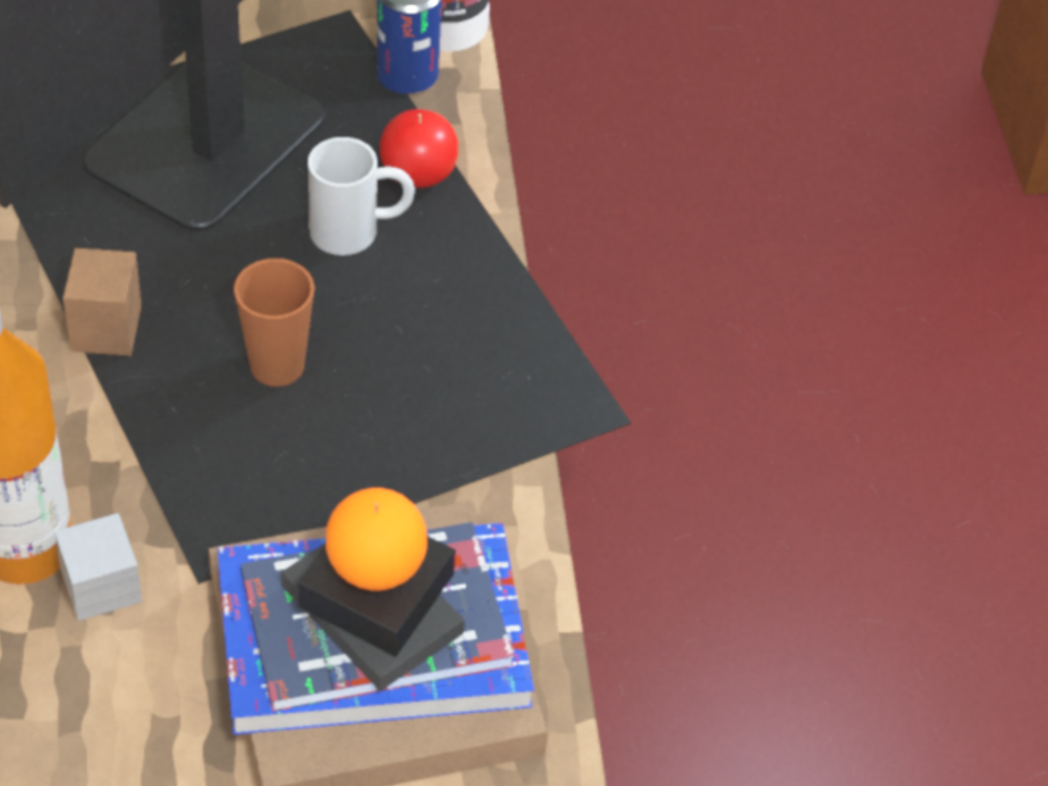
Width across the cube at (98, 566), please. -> 0.06 metres
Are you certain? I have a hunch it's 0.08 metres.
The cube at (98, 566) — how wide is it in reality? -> 0.06 metres
